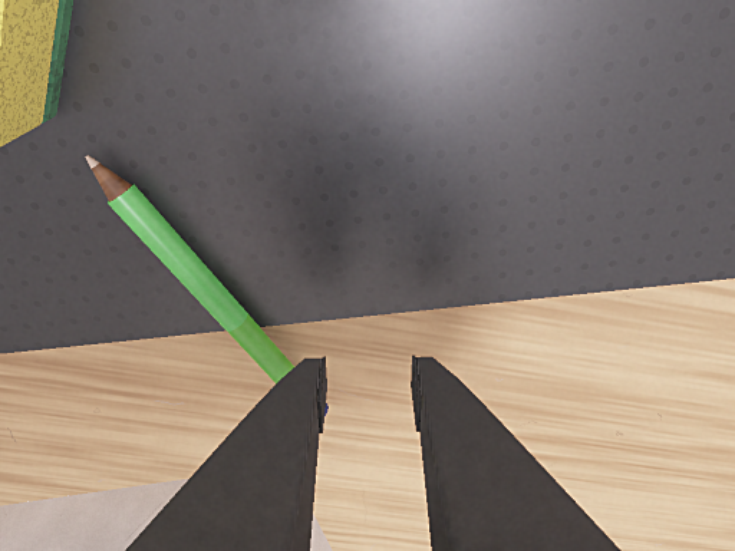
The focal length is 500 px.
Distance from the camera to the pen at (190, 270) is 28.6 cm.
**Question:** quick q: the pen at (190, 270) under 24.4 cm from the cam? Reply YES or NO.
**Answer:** NO.

